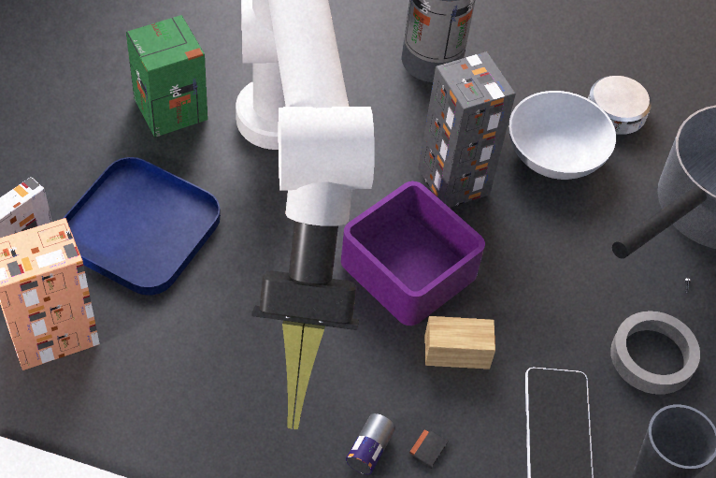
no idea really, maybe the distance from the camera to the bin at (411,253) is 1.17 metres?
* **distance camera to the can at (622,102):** 1.68 metres
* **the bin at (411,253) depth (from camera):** 1.55 metres
